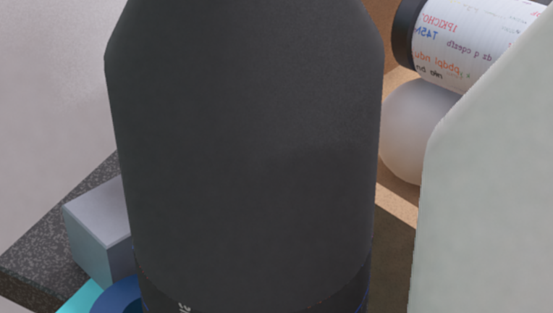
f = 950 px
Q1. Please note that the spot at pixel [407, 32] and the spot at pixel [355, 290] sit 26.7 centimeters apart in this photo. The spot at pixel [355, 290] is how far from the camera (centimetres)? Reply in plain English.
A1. 38 centimeters.

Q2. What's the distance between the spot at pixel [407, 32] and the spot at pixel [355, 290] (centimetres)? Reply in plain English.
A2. Straight line: 26.7 centimeters.

